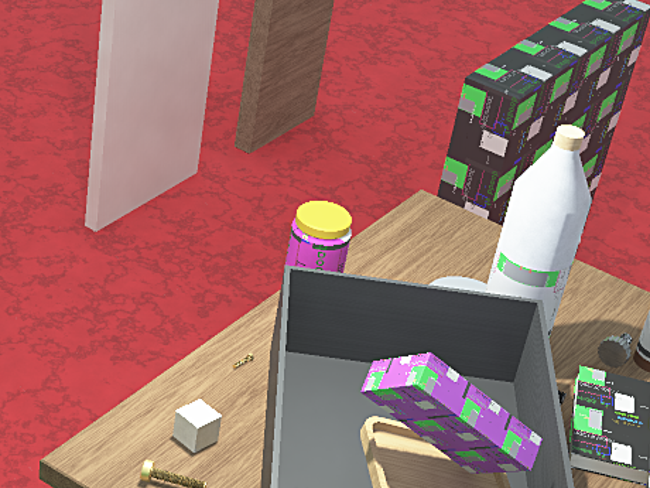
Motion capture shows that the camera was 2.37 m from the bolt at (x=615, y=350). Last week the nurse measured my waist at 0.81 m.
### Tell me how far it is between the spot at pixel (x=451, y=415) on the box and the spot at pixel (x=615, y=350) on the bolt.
It comes to 0.57 m.

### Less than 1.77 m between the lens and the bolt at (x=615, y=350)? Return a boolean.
false

